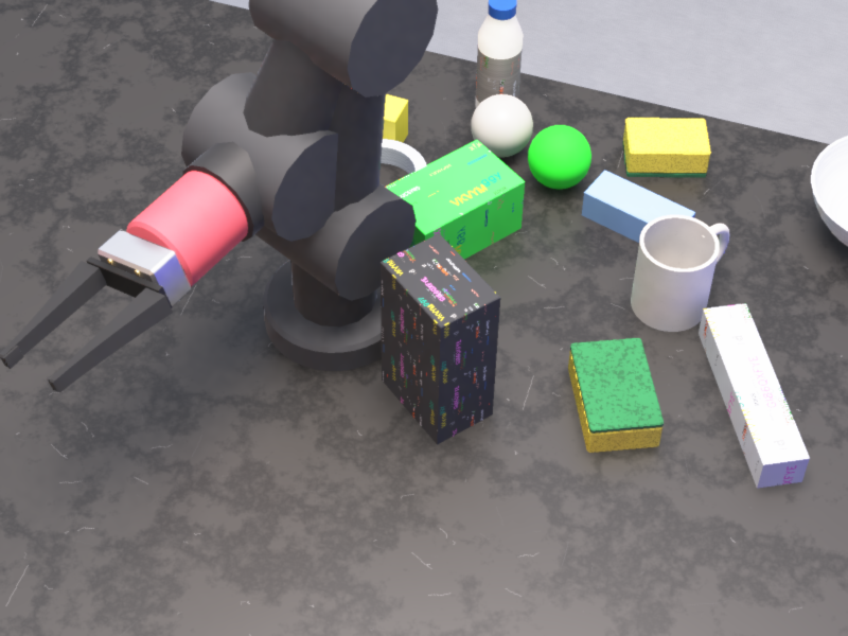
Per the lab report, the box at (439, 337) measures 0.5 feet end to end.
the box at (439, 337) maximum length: 0.5 feet.
